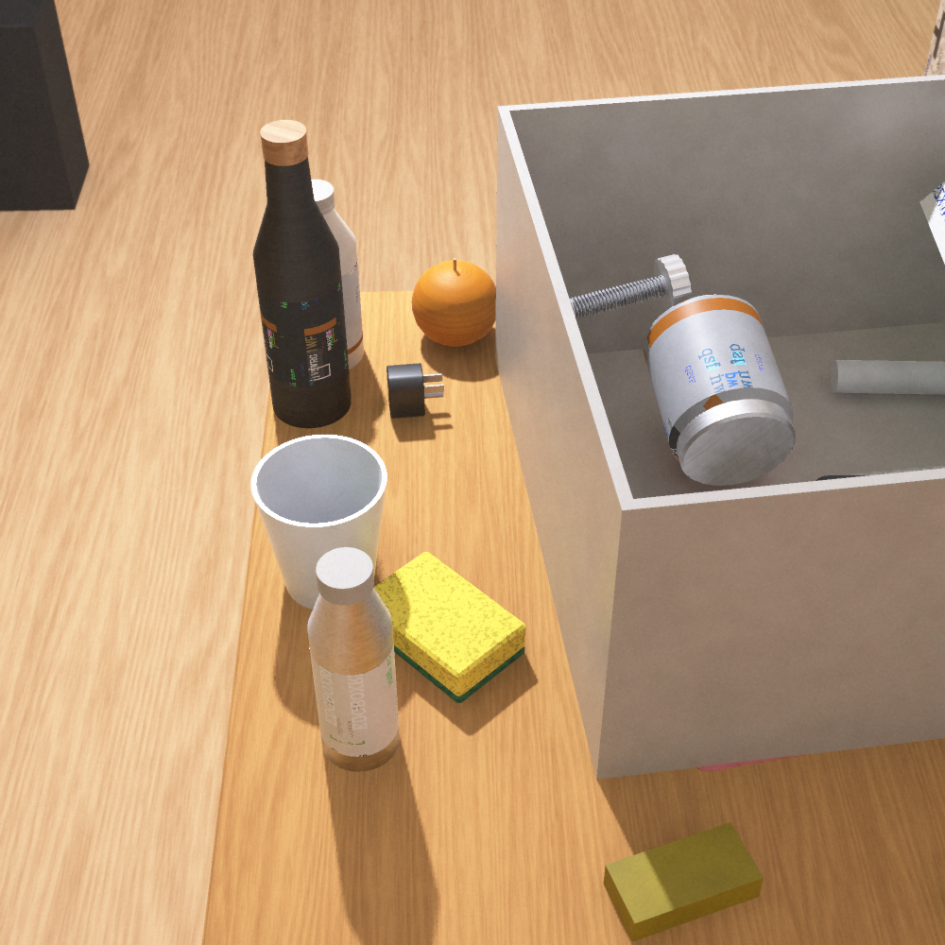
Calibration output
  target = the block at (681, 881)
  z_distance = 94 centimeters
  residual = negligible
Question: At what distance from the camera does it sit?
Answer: 94 centimeters

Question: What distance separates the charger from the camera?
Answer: 129.6 centimeters

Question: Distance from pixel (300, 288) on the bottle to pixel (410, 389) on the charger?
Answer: 15 centimeters

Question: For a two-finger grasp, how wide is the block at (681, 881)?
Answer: 5.1 centimeters

